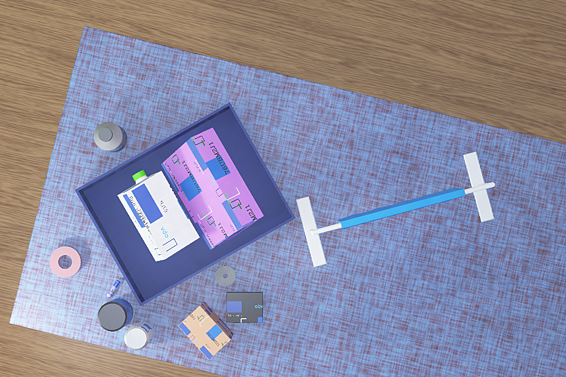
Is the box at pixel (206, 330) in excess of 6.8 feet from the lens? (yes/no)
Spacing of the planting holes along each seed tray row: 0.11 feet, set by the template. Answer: yes
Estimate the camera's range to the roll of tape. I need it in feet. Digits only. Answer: 9.6
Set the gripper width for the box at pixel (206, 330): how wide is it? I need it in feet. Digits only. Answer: 0.3
